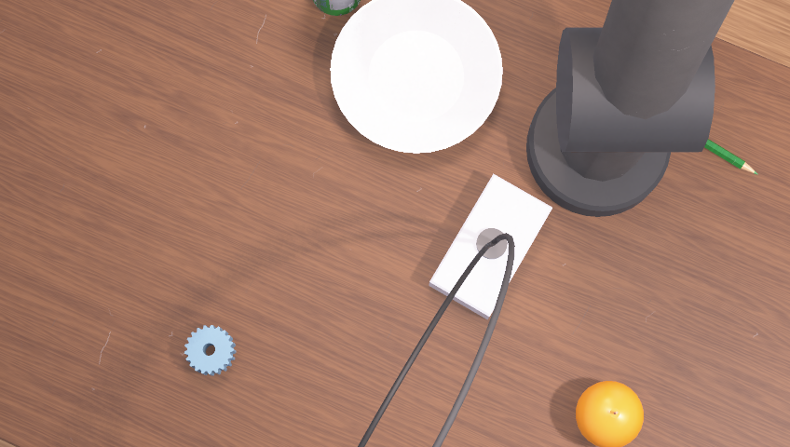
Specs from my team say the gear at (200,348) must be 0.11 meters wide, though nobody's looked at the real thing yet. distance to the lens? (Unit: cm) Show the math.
Physical size ≈ 4.7 cm
Opposite edges: (187, 338), (230, 360)
Apparent size = √((230 - 187)² + (360 - 338)²) = 48 px
Focal length ≈ 1240 px
Distance = focal length × physical size / apparent size = 1240 × 4.7 / 48 = 121.4 cm
